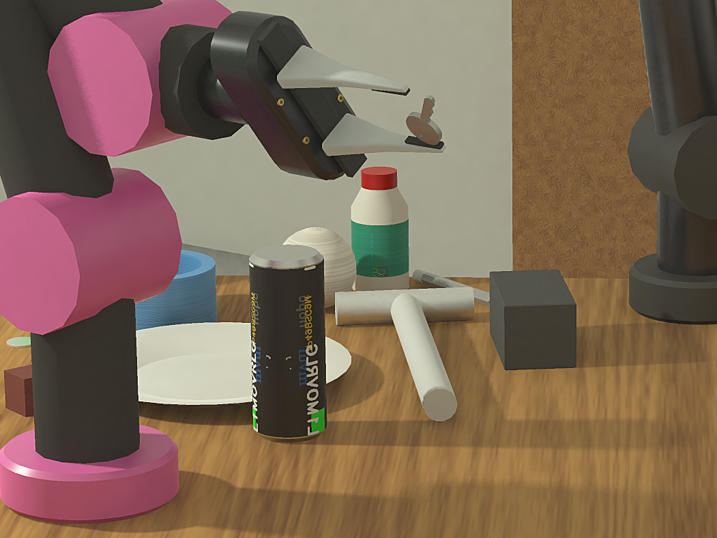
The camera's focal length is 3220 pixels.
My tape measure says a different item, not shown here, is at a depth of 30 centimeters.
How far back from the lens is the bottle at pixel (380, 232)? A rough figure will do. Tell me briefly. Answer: Estimated at 265 centimeters.
